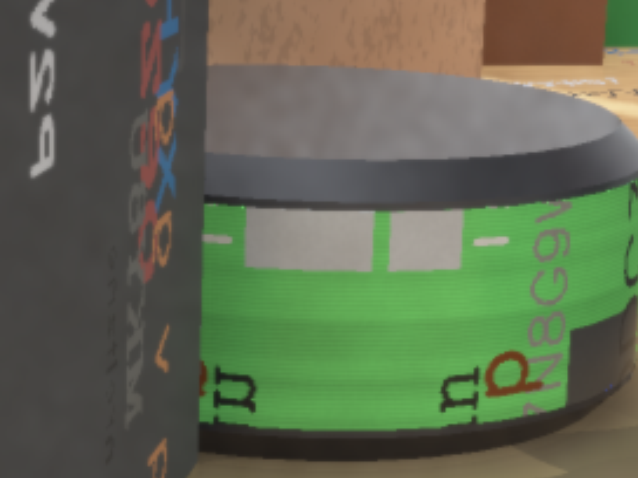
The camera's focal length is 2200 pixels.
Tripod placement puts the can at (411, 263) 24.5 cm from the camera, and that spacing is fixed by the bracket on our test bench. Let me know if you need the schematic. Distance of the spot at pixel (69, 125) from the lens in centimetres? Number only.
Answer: 18.3
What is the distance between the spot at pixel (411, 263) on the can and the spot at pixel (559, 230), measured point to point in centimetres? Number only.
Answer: 2
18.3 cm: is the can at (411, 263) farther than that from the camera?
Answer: yes
